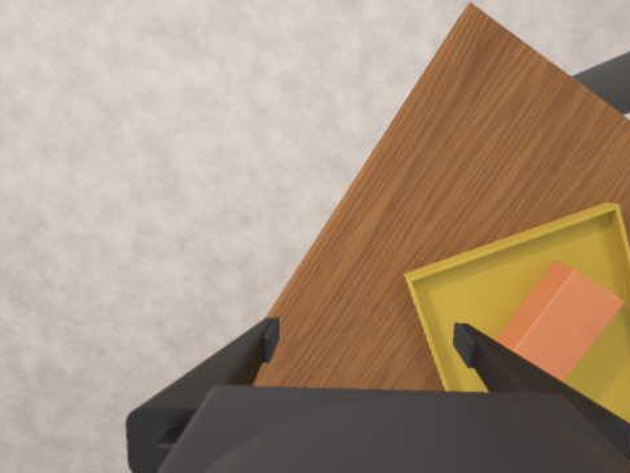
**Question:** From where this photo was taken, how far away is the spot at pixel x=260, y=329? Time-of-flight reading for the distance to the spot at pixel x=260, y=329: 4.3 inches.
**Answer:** 4.3 inches

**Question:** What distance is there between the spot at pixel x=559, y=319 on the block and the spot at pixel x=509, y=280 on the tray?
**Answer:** about 1.2 inches

